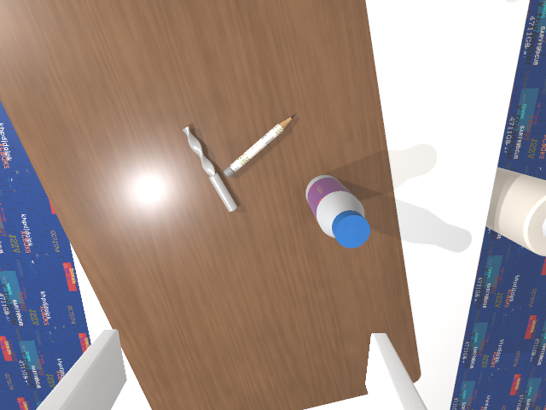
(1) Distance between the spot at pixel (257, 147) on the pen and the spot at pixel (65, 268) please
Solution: Roughly 121.2 centimetres
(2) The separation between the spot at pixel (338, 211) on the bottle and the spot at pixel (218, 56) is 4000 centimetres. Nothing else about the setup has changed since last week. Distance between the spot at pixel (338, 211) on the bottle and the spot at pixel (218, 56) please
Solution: About 20.5 centimetres, going by the photo. Is 4000 centimetres a typo?
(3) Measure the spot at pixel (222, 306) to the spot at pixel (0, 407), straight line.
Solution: Roughly 166.5 centimetres
